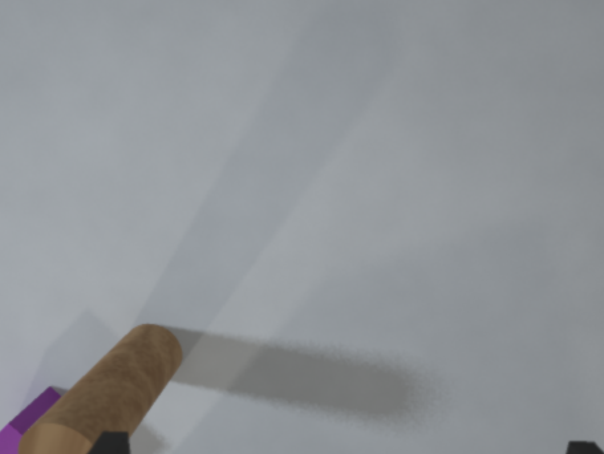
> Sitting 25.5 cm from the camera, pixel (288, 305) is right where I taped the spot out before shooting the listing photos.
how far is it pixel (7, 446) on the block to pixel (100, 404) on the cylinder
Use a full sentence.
Taking depth into account, pixel (7, 446) on the block and pixel (100, 404) on the cylinder are 10.4 cm apart.
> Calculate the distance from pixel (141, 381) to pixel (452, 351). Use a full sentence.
The segment joining pixel (141, 381) and pixel (452, 351) has a length of 15.6 cm.
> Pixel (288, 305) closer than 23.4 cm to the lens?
no
